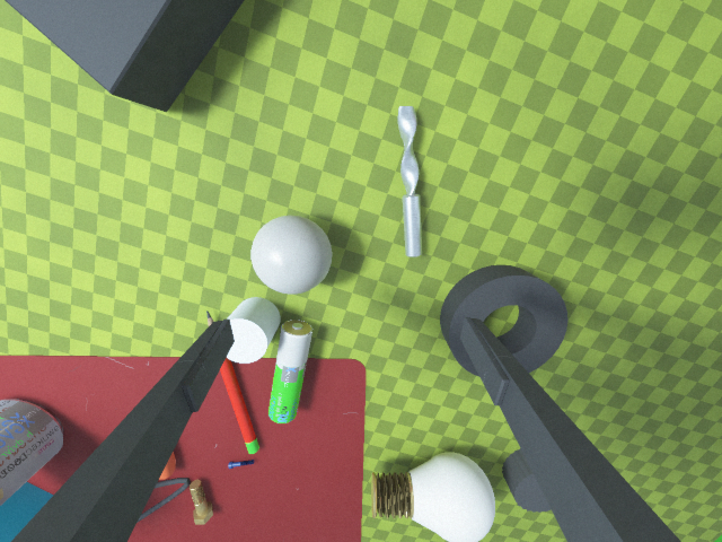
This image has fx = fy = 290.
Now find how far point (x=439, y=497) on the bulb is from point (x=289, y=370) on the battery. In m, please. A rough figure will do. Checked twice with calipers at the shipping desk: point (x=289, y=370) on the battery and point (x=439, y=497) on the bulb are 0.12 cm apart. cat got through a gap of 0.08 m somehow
About 0.12 m, going by the photo. Is 0.12 cm a typo?
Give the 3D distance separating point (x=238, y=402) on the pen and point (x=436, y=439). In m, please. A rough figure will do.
~0.14 m.
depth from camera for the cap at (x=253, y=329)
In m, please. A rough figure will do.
~0.15 m.
